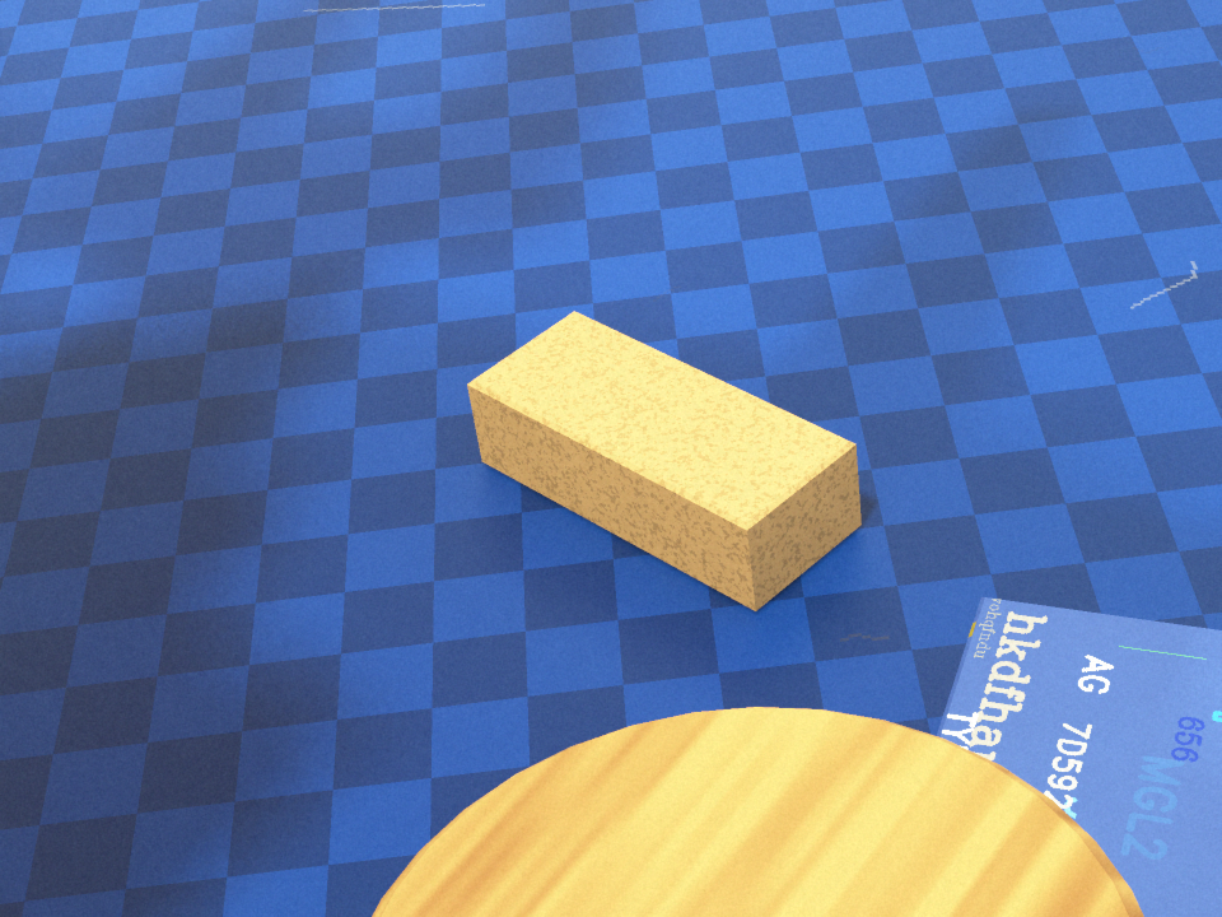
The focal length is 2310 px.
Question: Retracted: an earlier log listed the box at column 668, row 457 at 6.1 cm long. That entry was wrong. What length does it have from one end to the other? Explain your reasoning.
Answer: Distance from the camera: about 43.3 cm
Edge pixels: (501, 361), (836, 544)
Span in the image = sqrt((836 - 501)^2 + (544 - 361)^2) = 382 px
Real span = distance from the camera * span in the image / focal length = 43.3 * 382 / 2310 = 7.2 cm
